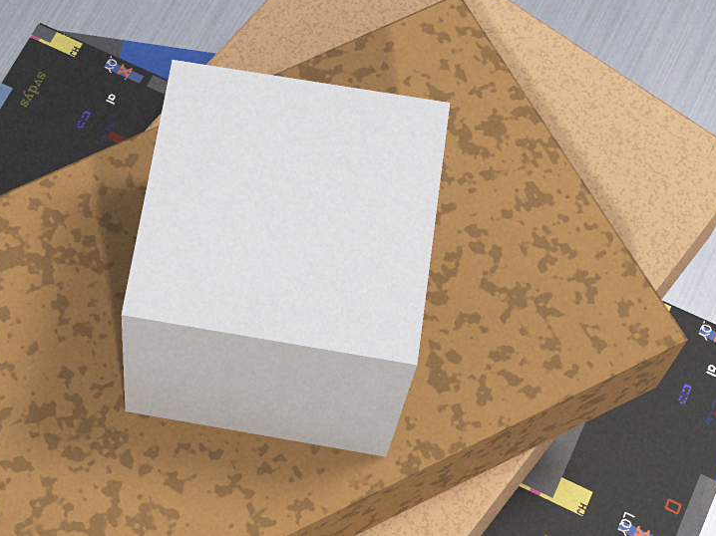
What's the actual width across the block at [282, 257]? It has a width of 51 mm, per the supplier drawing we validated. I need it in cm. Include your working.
Real span = 5.1 cm (given)
No estimate is needed, so the answer is 5.1 cm.
